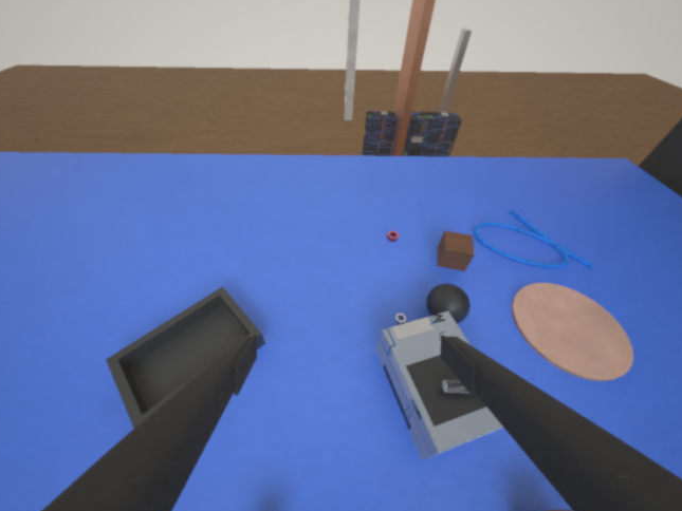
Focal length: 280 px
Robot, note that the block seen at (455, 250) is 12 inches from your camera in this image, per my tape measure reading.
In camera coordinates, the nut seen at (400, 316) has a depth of 11 inches.
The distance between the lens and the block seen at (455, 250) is 12 inches.
